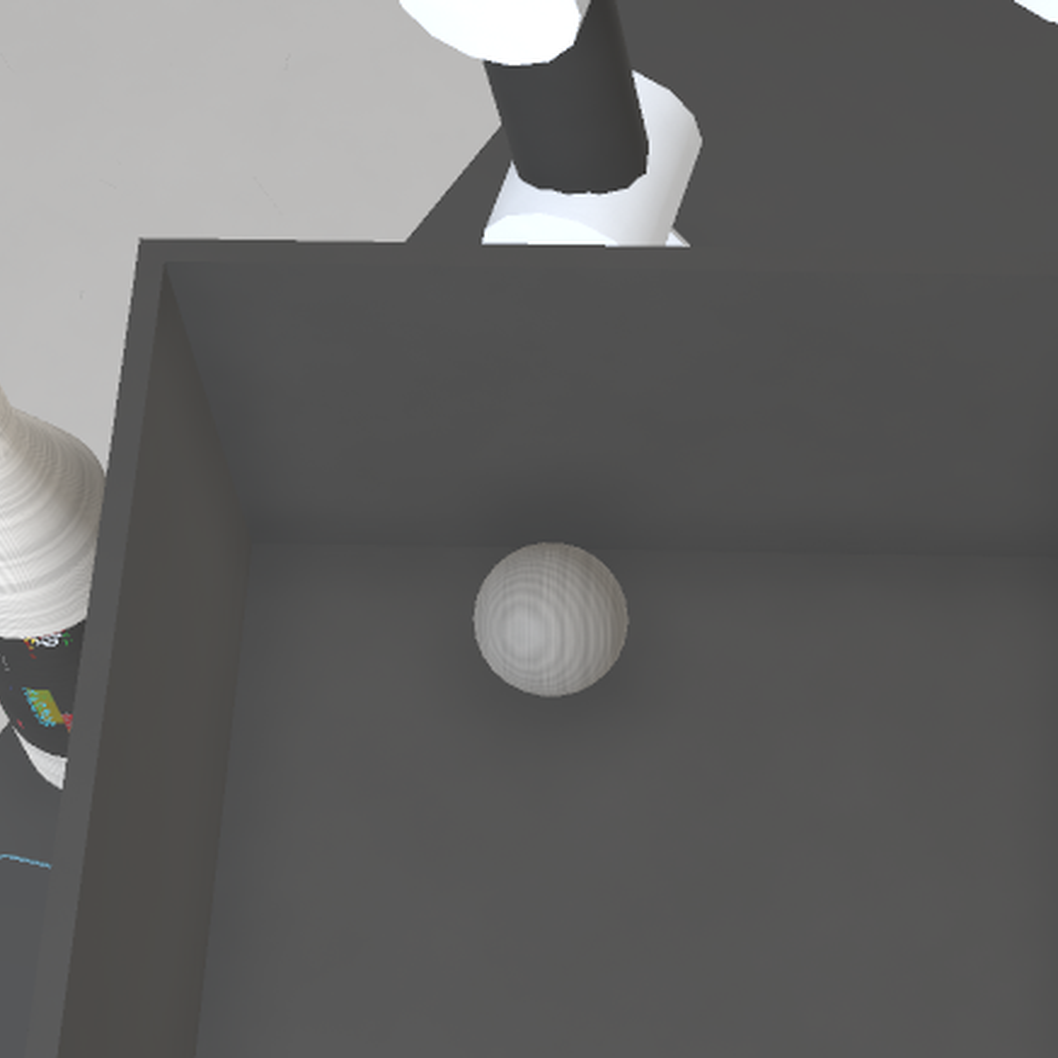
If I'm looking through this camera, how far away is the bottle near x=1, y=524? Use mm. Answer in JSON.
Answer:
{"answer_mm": 974}
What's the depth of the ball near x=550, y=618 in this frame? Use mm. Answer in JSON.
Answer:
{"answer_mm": 1124}
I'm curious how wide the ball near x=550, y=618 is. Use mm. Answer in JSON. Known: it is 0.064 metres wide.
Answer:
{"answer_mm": 64}
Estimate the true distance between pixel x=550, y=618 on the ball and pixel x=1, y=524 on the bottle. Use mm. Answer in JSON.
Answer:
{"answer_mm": 246}
